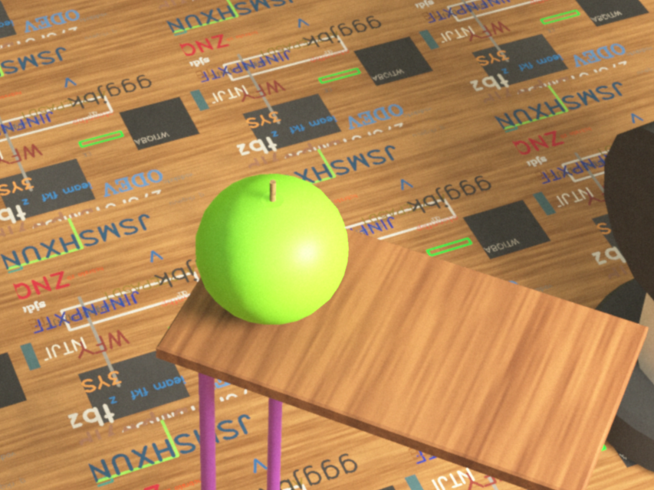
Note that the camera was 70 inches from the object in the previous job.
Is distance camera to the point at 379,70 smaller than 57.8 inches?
yes
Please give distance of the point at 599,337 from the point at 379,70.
21 inches
